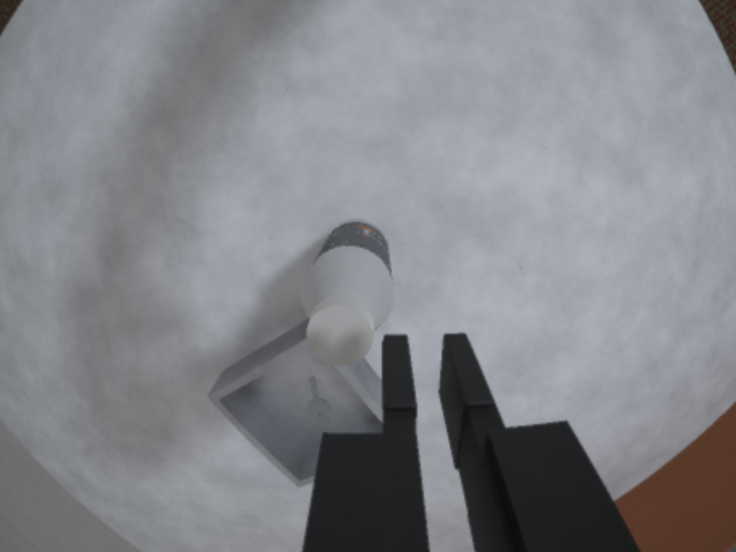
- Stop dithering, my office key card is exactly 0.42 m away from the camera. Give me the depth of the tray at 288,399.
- 0.363 m
